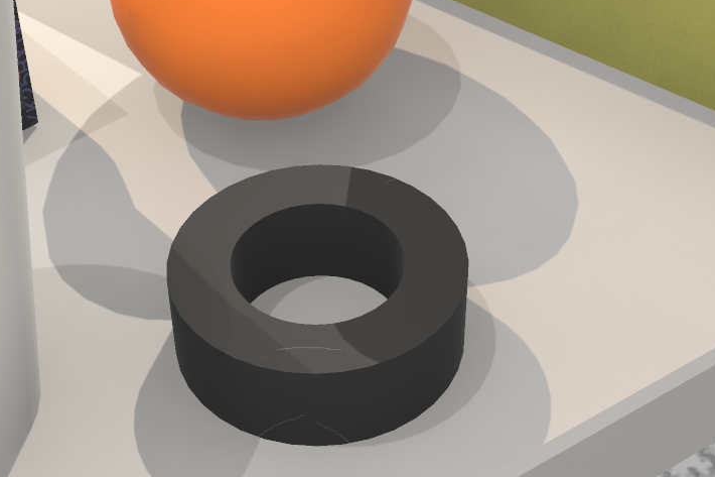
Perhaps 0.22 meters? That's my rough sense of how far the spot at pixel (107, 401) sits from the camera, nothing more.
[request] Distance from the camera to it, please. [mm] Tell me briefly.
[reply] The spot at pixel (107, 401) sits about 280 mm away.
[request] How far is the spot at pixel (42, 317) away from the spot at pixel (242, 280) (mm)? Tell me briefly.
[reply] Approximately 40 mm.
